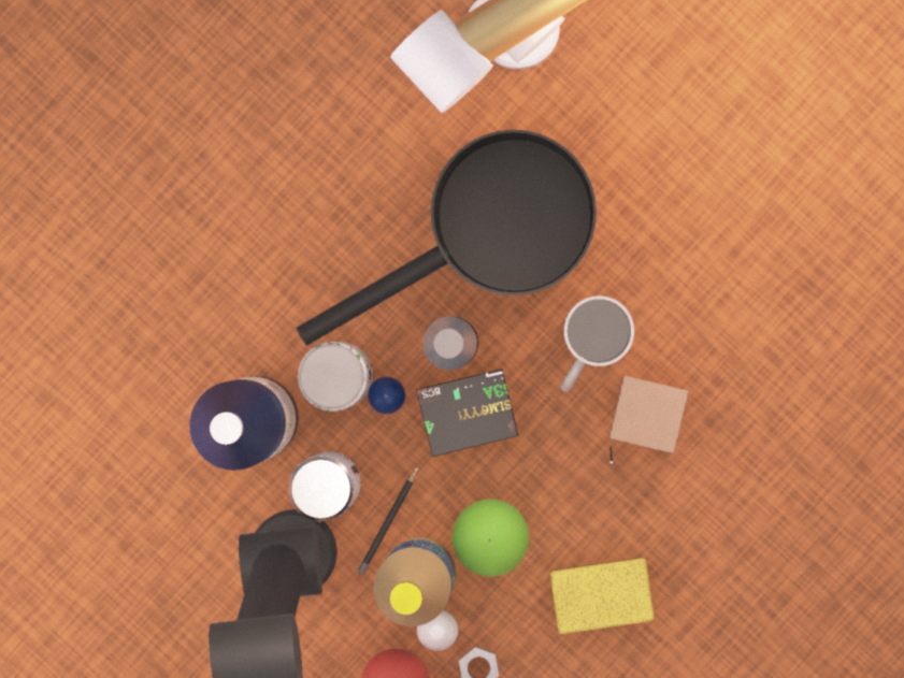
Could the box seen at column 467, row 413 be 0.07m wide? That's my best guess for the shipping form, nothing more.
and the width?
0.09m

